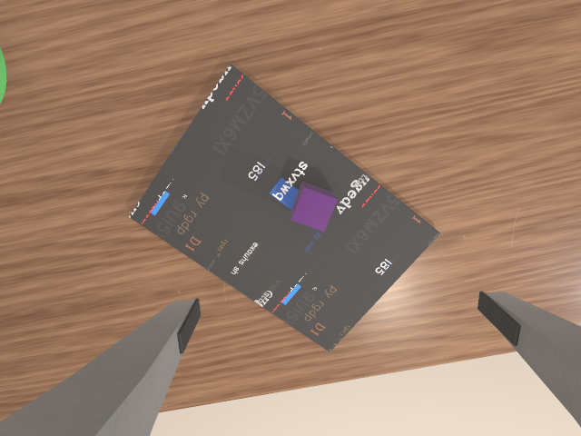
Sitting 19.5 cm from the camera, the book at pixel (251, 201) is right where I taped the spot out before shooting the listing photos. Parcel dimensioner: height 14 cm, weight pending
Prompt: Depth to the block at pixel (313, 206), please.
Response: roughly 17.7 cm

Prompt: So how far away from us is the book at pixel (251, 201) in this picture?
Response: 19.5 cm

